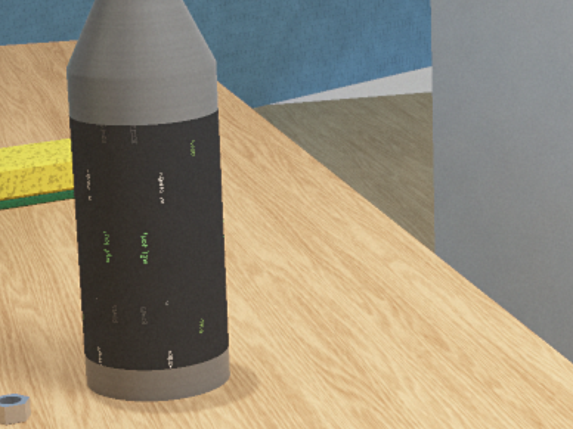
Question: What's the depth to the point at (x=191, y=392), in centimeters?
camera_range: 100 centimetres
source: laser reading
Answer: 100 centimetres

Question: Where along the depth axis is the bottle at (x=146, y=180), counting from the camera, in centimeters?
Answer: 96.7 centimetres

